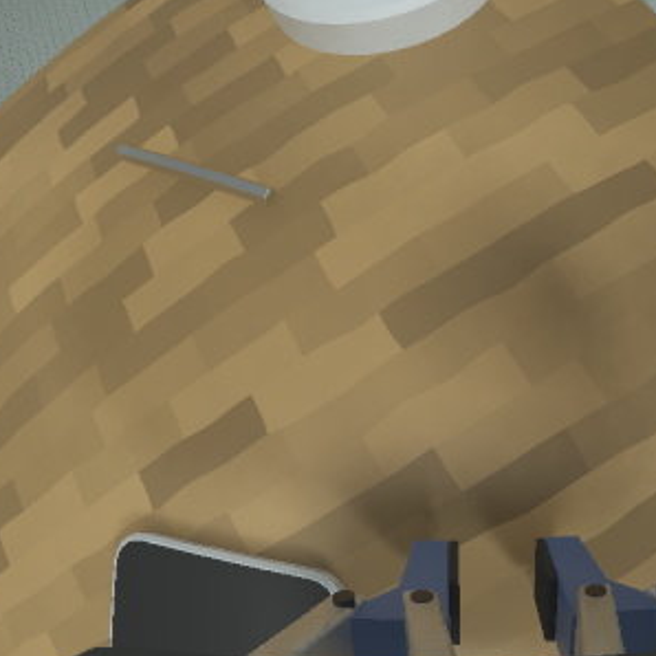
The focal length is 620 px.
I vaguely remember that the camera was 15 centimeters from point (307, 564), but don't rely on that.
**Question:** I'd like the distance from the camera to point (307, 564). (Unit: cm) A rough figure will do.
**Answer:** 17 centimeters

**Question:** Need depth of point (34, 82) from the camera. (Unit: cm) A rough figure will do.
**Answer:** 26 centimeters

